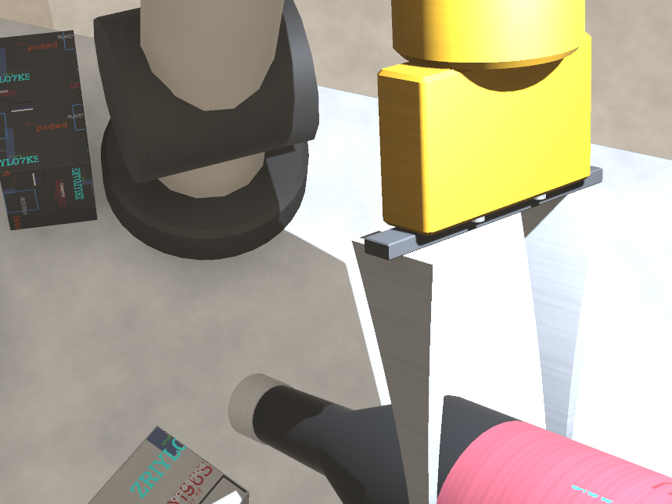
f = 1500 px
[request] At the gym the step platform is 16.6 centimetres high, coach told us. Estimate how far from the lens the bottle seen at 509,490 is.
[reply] 55.5 centimetres.
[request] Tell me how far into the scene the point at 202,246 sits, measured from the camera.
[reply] 100.3 centimetres.
